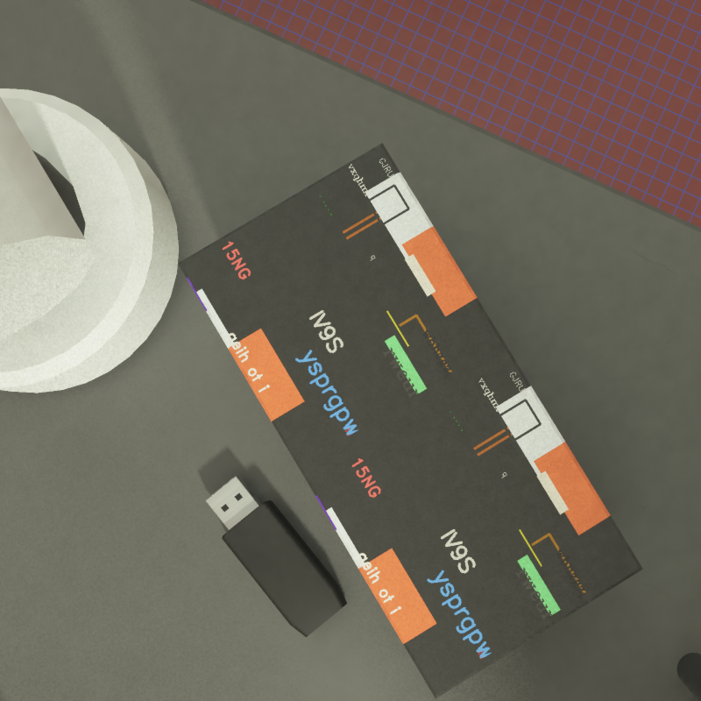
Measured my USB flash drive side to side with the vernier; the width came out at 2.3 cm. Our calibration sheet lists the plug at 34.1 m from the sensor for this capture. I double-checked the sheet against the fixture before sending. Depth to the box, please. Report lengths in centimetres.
27.5 cm

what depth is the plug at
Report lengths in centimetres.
It looks closer to 34.1 cm, so I'd double-check that 34.1 m.

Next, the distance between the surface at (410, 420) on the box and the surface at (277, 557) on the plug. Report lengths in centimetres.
9.3 cm

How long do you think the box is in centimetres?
12.3 cm

